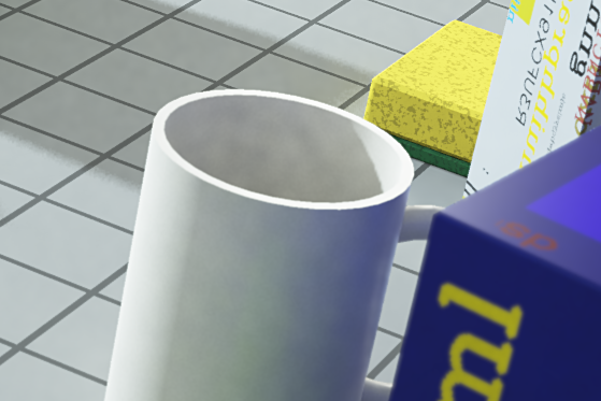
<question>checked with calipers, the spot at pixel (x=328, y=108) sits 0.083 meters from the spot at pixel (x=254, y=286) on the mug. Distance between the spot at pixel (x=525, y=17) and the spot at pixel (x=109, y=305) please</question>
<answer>As the crow flies, the spot at pixel (x=525, y=17) to the spot at pixel (x=109, y=305) is 0.182 meters.</answer>
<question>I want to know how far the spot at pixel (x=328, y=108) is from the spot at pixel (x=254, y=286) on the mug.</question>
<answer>A straight line from the spot at pixel (x=254, y=286) on the mug to the spot at pixel (x=328, y=108) would be 0.083 meters long.</answer>
